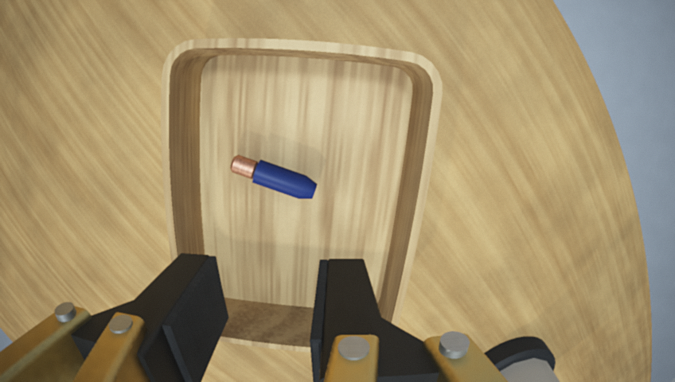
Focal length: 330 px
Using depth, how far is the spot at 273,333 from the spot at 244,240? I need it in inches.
2.3 in.
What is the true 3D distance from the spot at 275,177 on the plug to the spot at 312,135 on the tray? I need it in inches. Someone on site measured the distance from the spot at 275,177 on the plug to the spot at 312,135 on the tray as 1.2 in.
1.2 in.
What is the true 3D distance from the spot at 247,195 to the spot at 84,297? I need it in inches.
7.6 in.
